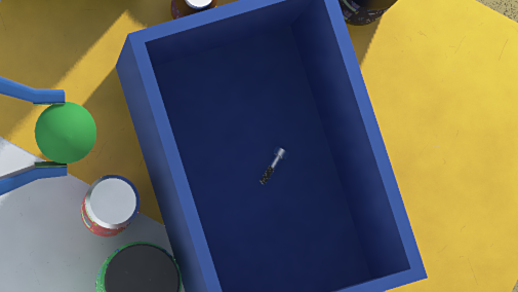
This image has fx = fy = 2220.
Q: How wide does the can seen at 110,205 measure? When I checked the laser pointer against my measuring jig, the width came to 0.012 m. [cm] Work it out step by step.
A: Depth ≈ 216.3 cm
Edge pixels: (86, 194), (134, 218)
Size in pixels = √((134 − 86)² + (218 − 194)²) = 54 px
Real size = depth × size in pixels / focal length = 216.3 × 54 / 2220 = 5.3 cm
